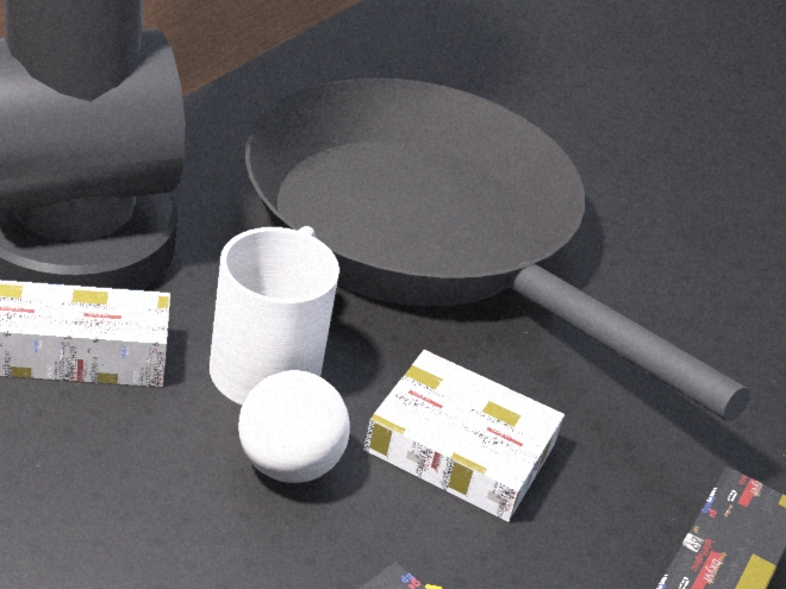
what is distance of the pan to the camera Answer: approximately 97.7 cm
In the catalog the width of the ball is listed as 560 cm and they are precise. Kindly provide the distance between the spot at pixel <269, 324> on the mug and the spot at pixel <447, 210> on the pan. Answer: approximately 26.1 cm
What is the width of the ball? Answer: That 560 cm doesn't fit this picture. I'd estimate 6 cm.
